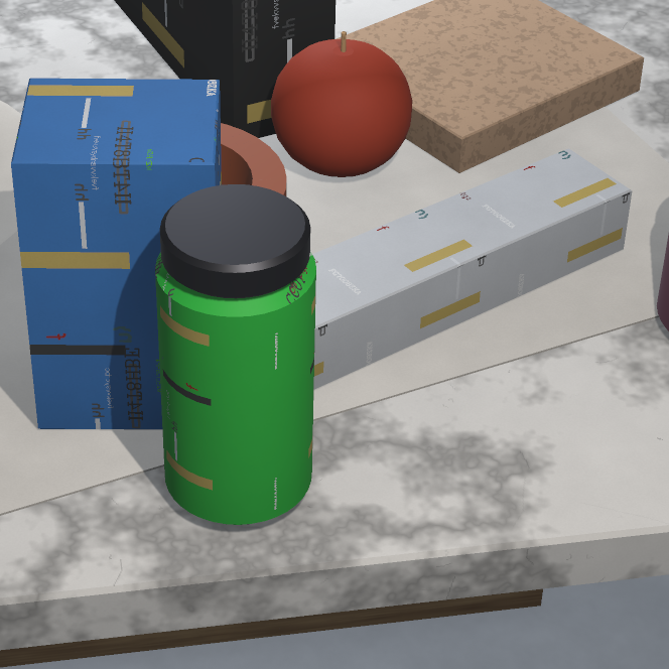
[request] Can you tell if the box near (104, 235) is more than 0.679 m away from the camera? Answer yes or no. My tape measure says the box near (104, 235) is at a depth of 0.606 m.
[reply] no
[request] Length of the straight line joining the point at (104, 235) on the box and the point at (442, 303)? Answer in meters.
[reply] 0.151 m
